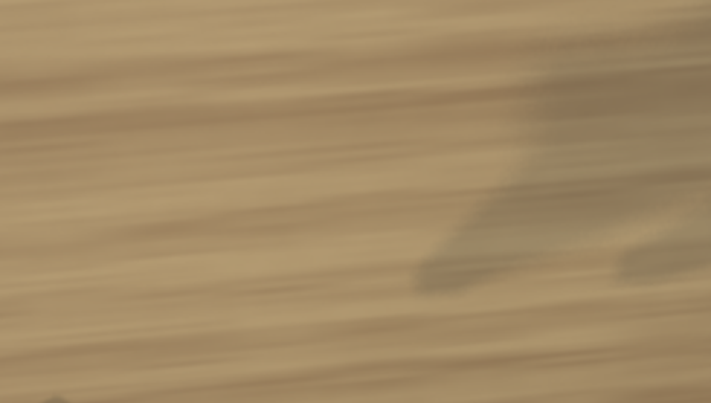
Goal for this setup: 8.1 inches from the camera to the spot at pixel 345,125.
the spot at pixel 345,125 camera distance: 5.6 inches
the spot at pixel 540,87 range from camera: 5.7 inches
